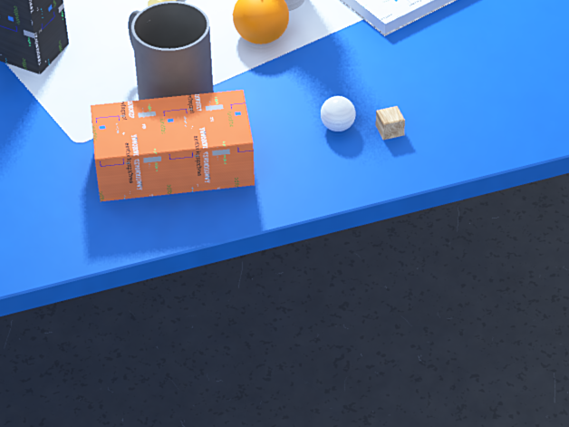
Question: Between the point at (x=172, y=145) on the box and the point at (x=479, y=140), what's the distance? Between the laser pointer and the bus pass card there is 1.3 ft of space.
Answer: 1.2 ft

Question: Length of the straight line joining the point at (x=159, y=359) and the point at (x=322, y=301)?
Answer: 0.9 ft

